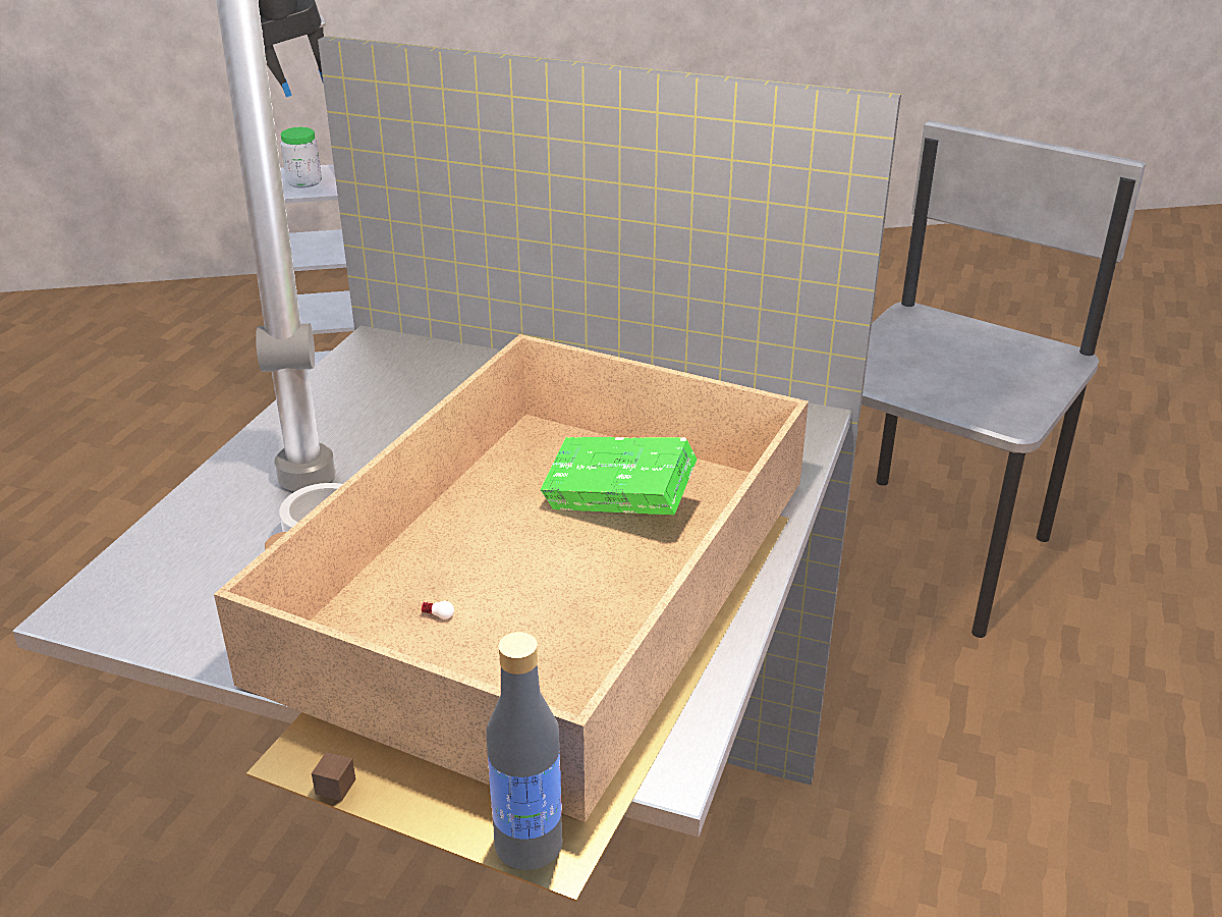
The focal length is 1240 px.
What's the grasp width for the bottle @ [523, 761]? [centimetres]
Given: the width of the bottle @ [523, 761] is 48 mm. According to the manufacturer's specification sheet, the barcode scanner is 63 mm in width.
4.8 cm
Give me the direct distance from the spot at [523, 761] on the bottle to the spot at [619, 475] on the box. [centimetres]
42.3 cm
